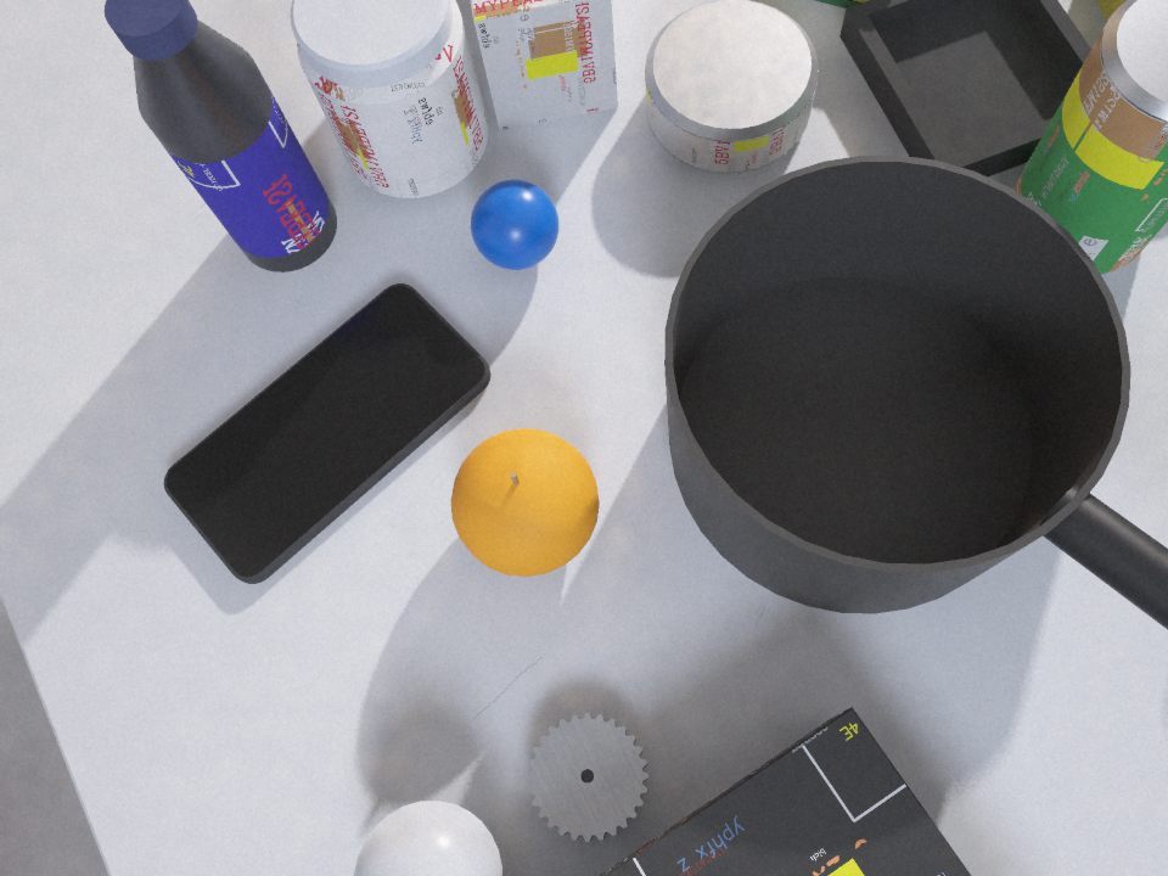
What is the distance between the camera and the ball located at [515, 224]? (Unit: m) 0.48 m or so.
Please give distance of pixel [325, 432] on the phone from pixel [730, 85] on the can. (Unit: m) Looks like 0.256 m.
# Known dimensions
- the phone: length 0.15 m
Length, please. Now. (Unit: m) 0.15 m end to end.
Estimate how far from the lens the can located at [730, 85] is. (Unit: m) The camera is 0.5 m from the can located at [730, 85].
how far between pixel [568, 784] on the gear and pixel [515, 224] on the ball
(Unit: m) 0.247 m
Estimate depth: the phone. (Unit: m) It's 0.483 m away.
